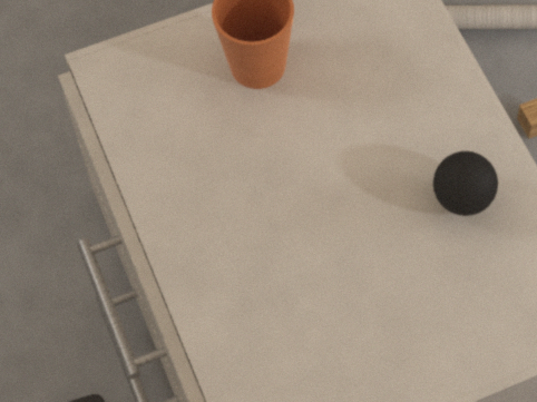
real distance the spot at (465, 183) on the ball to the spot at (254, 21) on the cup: 23.8 centimetres.
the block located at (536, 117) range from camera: 147.6 centimetres.
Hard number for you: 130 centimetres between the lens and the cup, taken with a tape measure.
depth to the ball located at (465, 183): 119.6 centimetres.
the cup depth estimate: 130 centimetres.
